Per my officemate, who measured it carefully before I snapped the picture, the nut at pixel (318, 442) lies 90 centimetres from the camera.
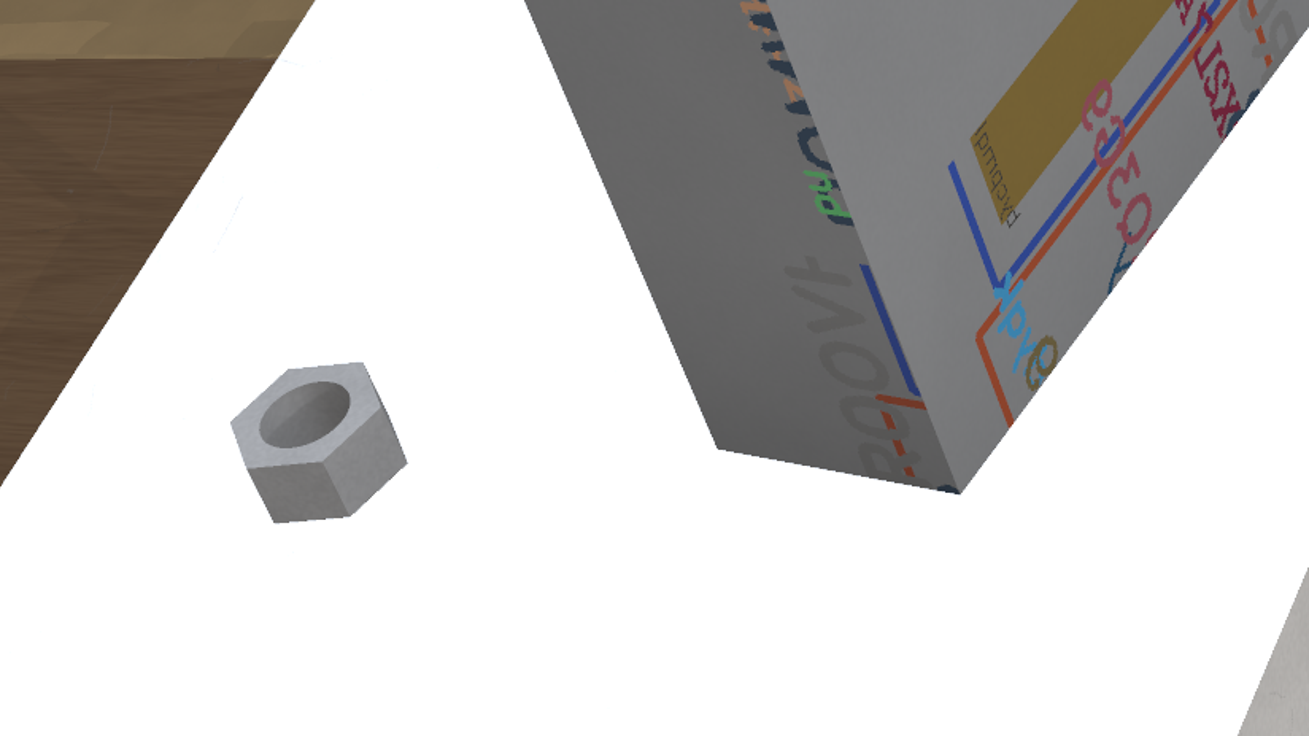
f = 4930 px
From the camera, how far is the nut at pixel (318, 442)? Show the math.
Distance from the camera ≈ 90.0 cm (given)
So the depth is 90.0 cm.
